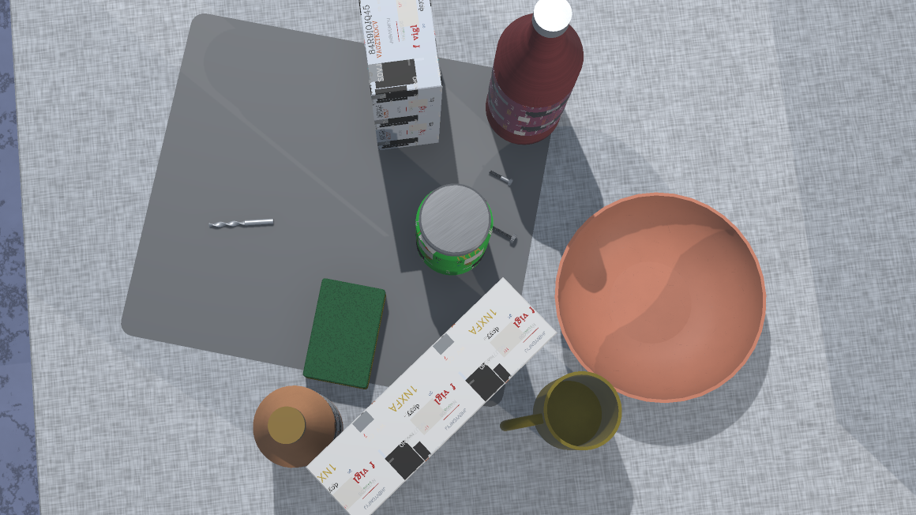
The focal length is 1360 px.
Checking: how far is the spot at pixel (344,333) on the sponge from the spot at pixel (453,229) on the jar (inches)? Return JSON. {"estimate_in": 6.5}
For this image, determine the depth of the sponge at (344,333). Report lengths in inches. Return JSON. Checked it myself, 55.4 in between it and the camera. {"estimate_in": 55.4}
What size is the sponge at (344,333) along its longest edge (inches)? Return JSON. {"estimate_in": 4.1}
